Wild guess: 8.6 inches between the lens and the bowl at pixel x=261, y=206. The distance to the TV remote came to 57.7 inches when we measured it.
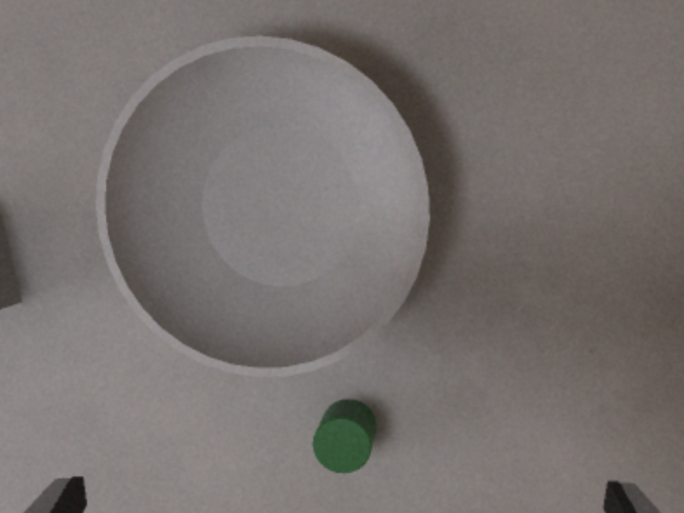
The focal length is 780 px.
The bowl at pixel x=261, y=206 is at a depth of 11 inches.
